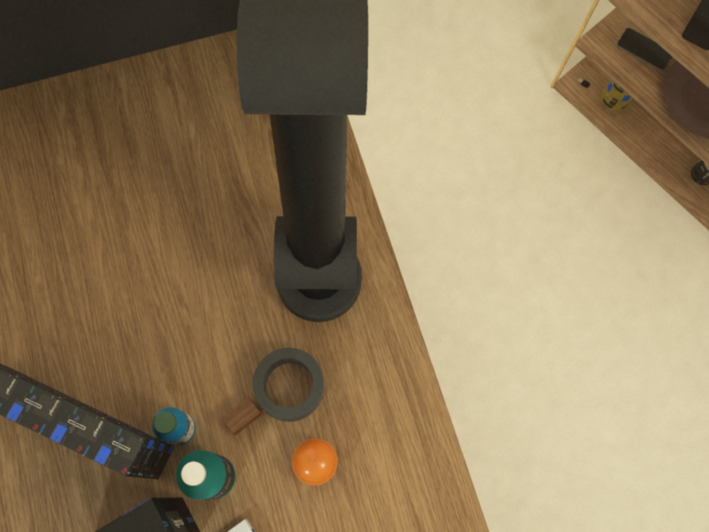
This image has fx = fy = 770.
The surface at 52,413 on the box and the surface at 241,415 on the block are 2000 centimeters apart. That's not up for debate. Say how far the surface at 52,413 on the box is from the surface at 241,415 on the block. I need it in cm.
About 28.2 centimeters, going by the photo. Is 2000 centimeters a typo?
